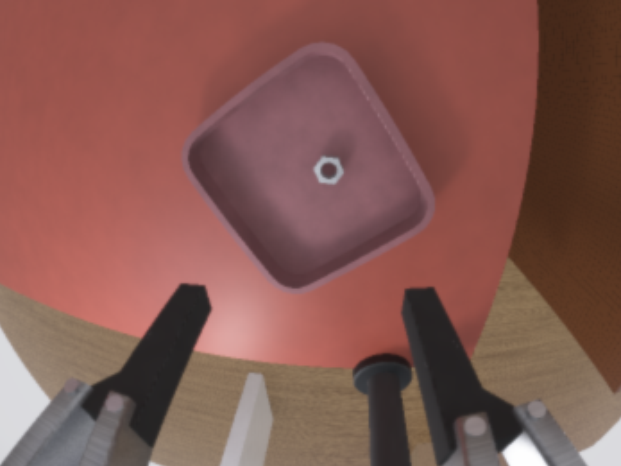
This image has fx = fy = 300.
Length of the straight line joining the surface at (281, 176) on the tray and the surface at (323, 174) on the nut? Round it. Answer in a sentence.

The vector from the surface at (281, 176) on the tray to the surface at (323, 174) on the nut has a length of 0.04 metres.

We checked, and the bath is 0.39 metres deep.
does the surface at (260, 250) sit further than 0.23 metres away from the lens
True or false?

True

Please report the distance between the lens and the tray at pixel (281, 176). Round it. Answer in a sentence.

The camera sees the tray at pixel (281, 176) at a depth of 0.31 metres.

